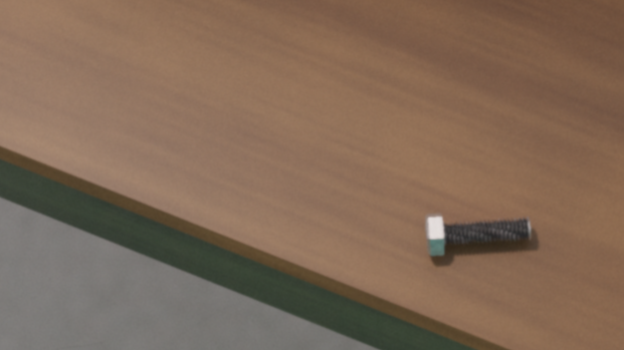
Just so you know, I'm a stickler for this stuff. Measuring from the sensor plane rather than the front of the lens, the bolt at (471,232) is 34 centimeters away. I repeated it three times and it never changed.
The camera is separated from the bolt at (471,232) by 34 centimeters.
